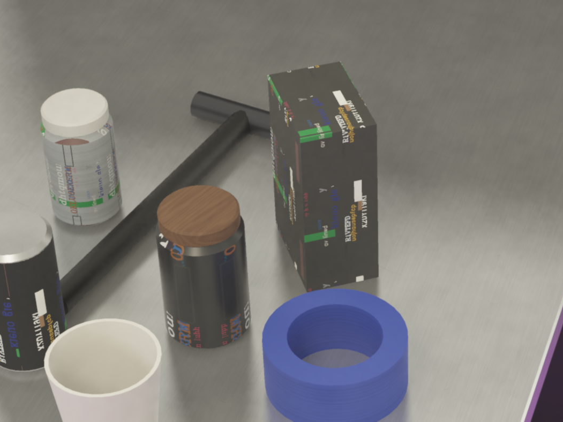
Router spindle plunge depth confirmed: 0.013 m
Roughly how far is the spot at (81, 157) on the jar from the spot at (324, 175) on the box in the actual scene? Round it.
about 0.2 m
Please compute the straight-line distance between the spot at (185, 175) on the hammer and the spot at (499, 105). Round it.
about 0.3 m
